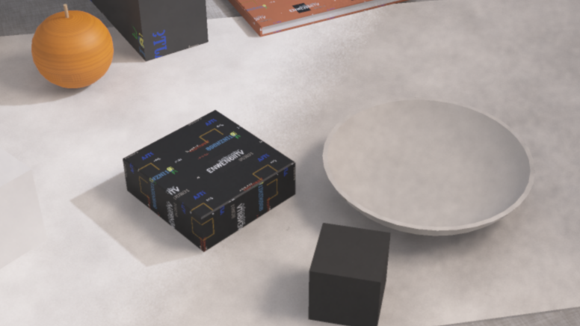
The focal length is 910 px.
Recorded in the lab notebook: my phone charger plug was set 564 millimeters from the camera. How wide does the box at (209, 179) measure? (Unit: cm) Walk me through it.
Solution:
Depth: about 58.5 cm
Edges: (154, 211), (263, 141)
Span in the image = sqrt((263 - 154)^2 + (211 - 141)^2) = 130 px
Real span = depth * span in the image / focal length = 58.5 * 130 / 910 = 8.4 cm
